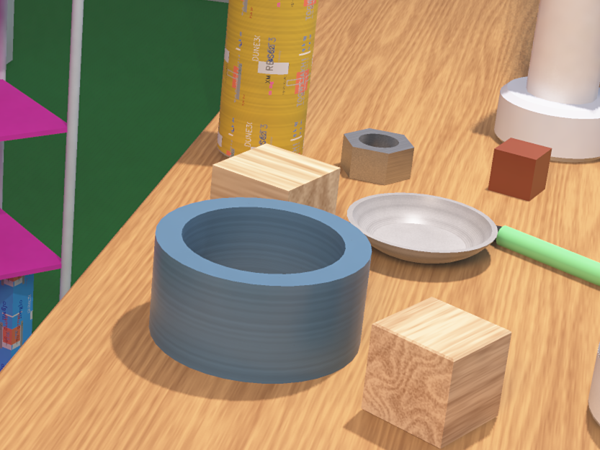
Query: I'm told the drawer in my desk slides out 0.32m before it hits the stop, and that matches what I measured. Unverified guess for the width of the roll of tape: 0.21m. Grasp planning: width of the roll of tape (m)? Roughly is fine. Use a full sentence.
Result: Edge to edge, the roll of tape spans 0.1m.
